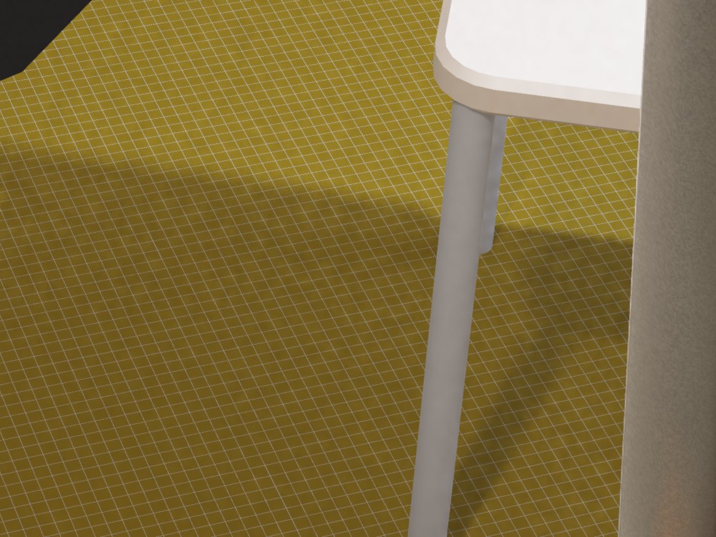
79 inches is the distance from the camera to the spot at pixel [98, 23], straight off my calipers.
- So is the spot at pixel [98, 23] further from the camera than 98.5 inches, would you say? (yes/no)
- No.
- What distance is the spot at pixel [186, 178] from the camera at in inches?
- 74.4 inches.
